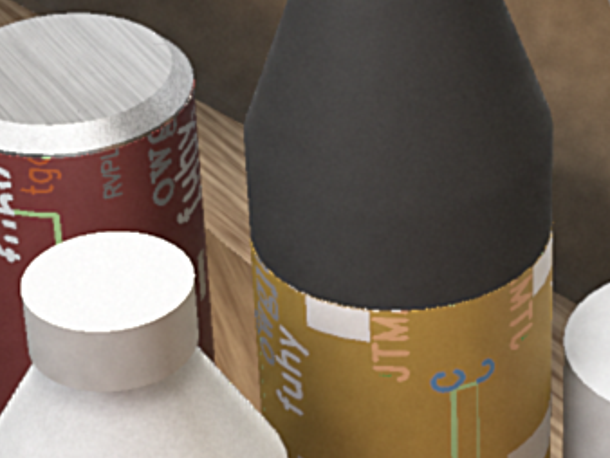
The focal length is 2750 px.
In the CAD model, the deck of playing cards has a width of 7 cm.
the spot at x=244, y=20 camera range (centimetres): 73
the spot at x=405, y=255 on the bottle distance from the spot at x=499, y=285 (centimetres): 2
